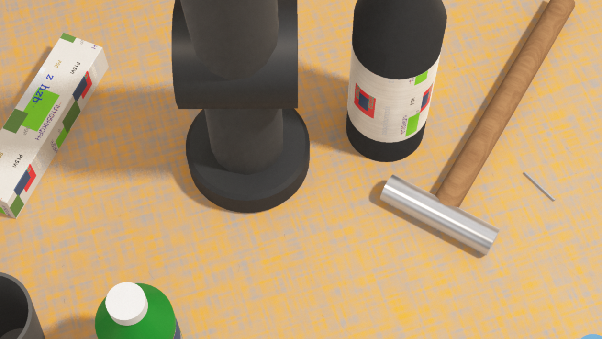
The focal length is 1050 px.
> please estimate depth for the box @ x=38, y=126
97.9 cm
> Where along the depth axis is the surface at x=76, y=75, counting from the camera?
100.4 cm
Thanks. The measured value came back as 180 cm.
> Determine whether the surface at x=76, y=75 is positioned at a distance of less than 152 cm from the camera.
nope
